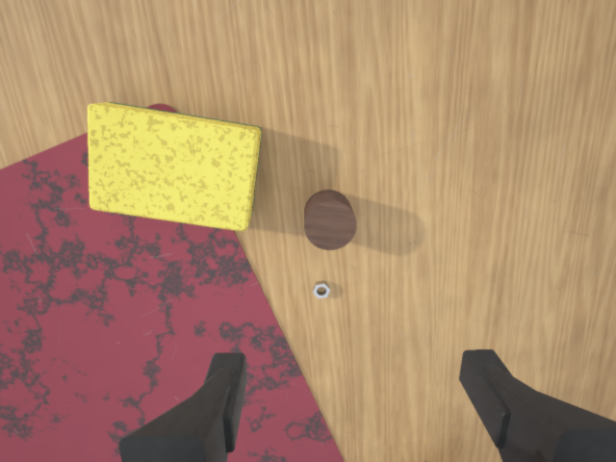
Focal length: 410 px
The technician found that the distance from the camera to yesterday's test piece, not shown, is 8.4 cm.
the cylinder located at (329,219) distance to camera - 29.3 cm.
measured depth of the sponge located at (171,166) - 27.7 cm.
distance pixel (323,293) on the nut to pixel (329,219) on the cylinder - 8 cm.
